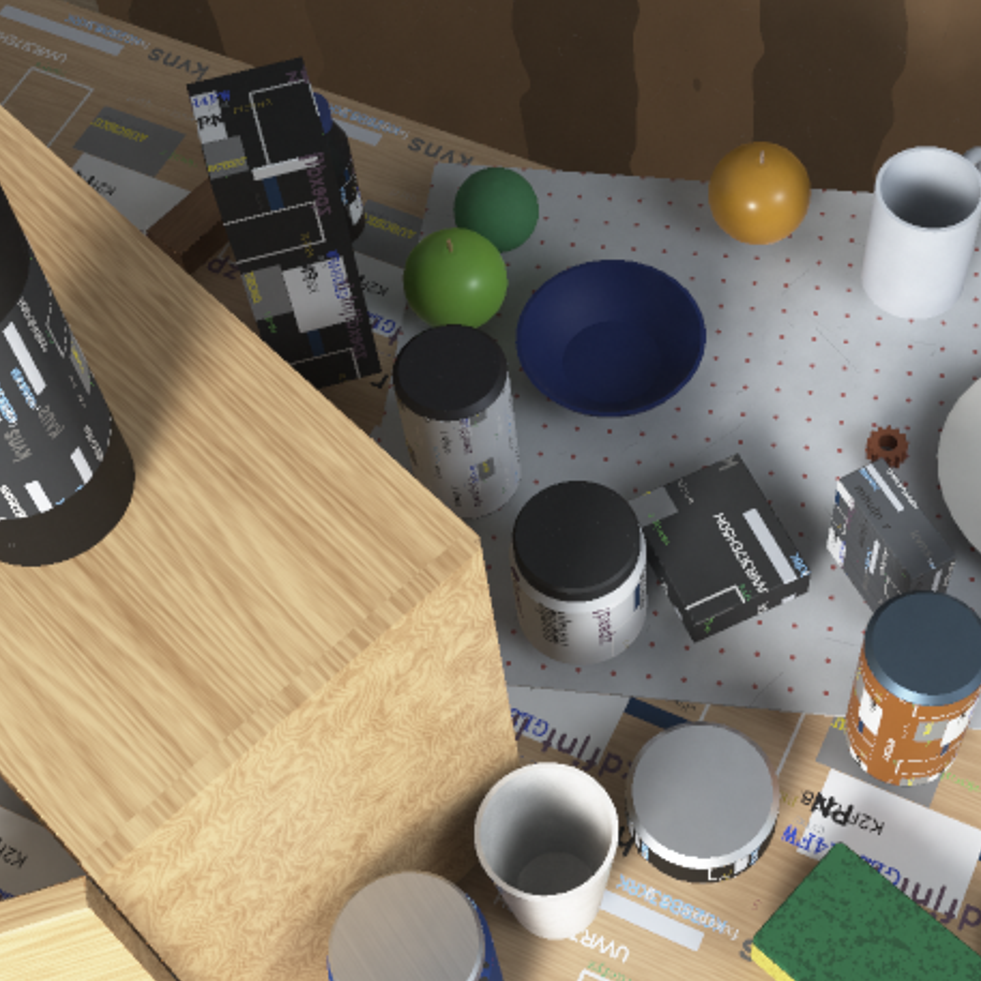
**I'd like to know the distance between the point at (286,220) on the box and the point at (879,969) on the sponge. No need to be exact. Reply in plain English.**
Approximately 52 centimetres.

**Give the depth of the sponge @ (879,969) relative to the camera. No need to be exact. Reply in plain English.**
Depth: 94 centimetres.

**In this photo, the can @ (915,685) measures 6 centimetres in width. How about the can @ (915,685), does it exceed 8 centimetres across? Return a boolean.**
False

